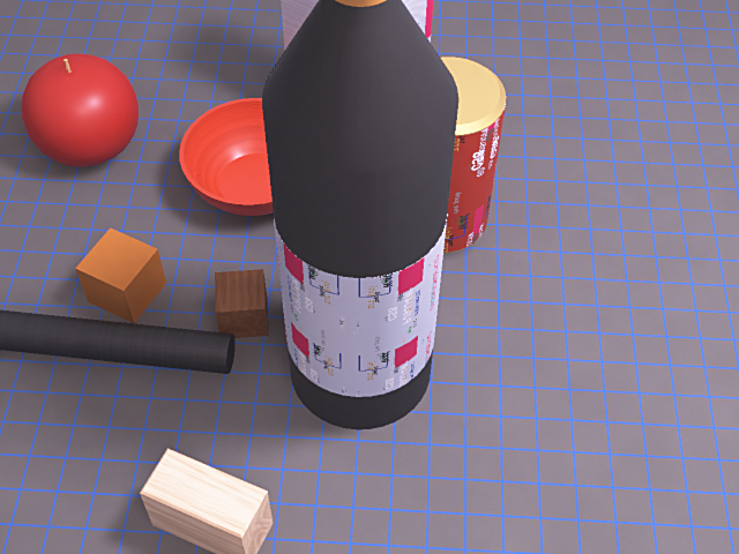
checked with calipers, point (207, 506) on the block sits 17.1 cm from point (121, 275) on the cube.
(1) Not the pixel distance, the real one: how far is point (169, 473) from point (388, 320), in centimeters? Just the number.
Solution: 14.6
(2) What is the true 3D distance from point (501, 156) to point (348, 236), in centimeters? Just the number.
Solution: 30.9
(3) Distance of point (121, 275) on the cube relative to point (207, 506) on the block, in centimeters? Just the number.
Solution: 17.1
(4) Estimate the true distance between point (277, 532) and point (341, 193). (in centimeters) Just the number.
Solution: 22.9
